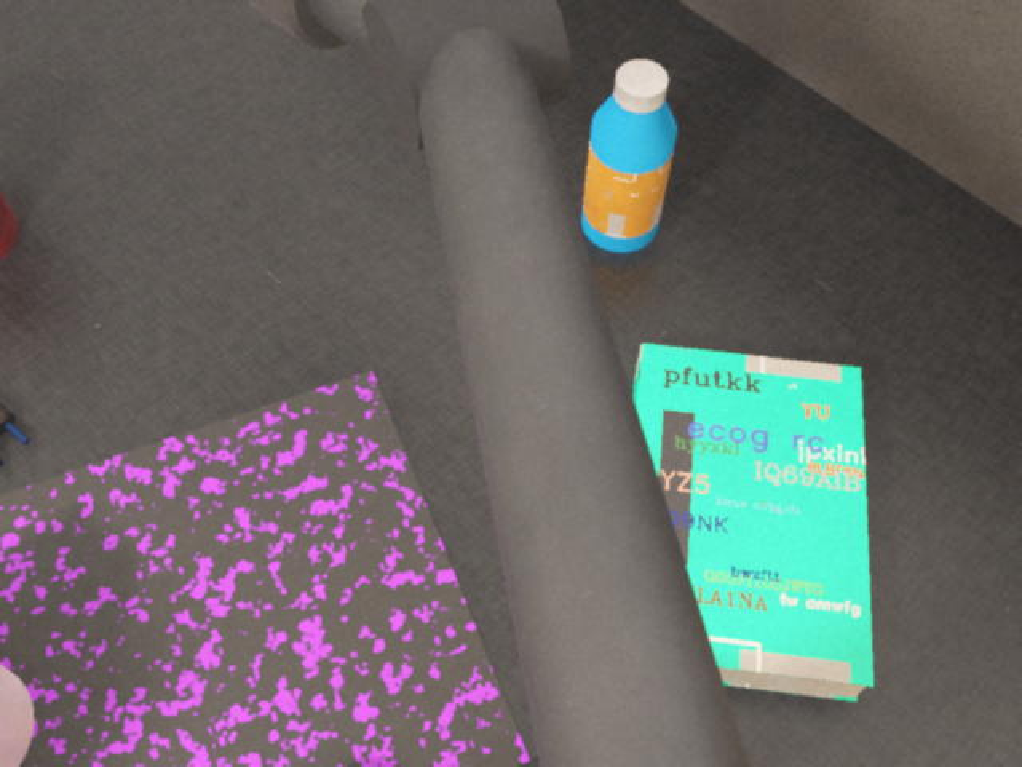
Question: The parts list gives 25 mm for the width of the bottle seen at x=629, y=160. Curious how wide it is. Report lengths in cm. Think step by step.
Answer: True size ~ 2.5 cm (as stated)
Answer: 2.5 cm
